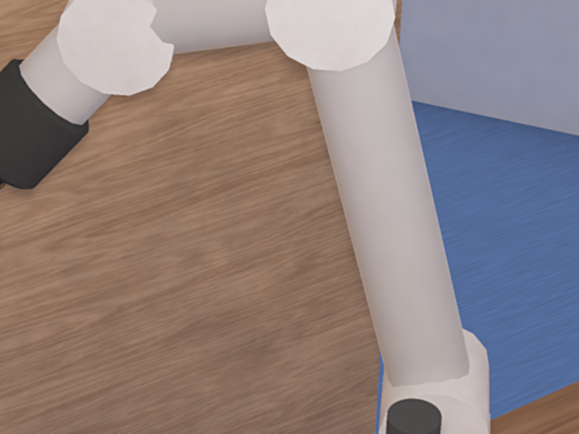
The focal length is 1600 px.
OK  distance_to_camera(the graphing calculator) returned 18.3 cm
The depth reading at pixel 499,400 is 250.9 cm.
